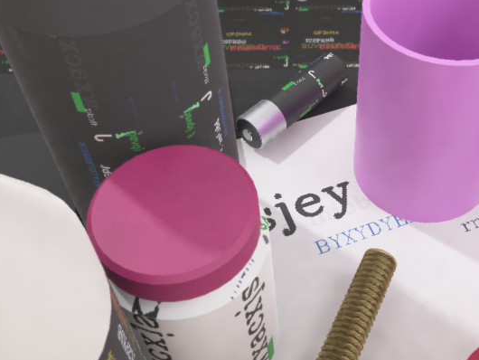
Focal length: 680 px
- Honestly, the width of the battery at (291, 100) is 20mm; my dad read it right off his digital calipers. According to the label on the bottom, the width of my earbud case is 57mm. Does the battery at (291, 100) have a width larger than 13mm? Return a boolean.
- True
